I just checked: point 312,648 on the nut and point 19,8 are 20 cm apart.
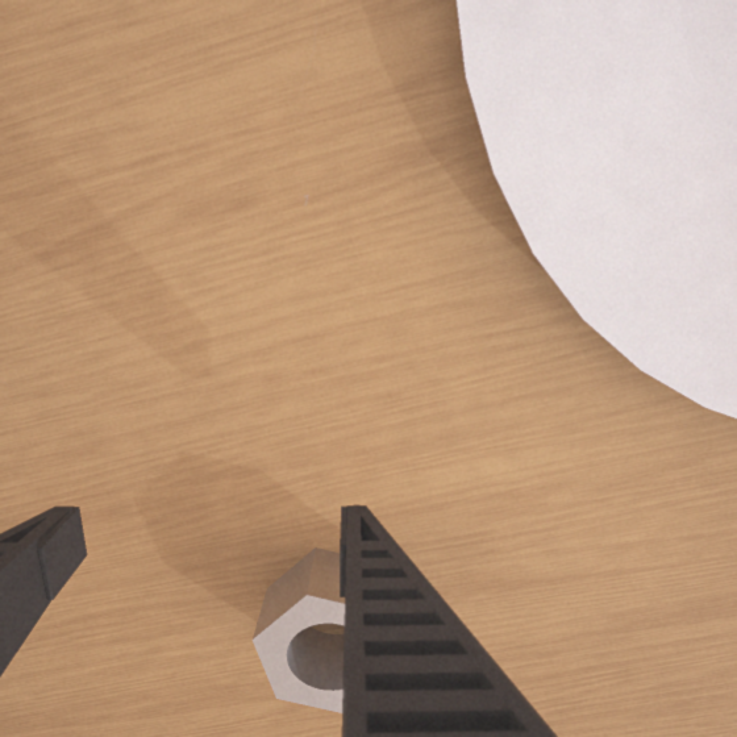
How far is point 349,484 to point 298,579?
3.4 cm.
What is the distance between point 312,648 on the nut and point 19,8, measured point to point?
20 cm.
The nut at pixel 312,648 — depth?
17.8 cm.
